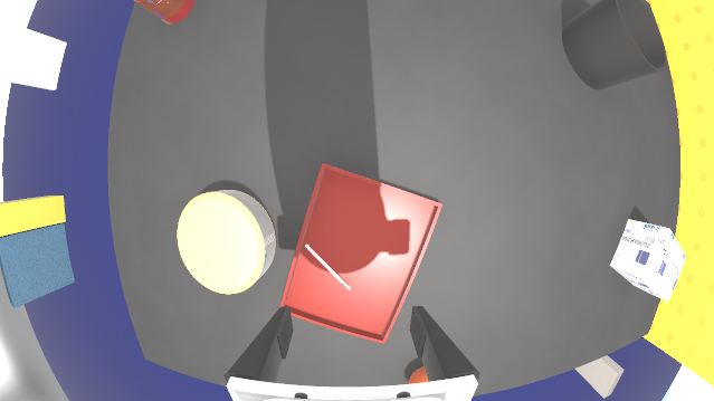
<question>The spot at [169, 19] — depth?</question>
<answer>0.191 metres</answer>
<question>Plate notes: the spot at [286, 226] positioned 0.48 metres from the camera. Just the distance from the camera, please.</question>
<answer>0.48 metres</answer>
